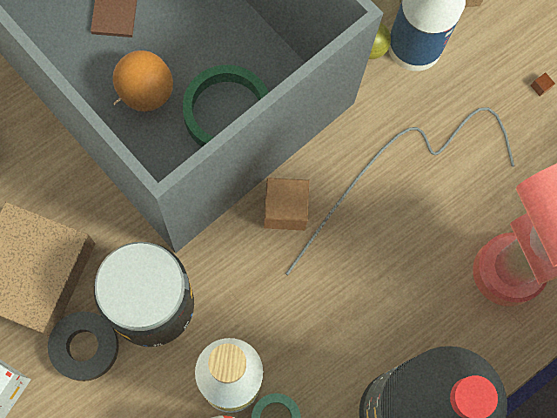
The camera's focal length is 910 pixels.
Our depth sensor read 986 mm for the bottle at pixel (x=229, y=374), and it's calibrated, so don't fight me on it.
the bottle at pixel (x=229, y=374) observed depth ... 986 mm
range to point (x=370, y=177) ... 1385 mm
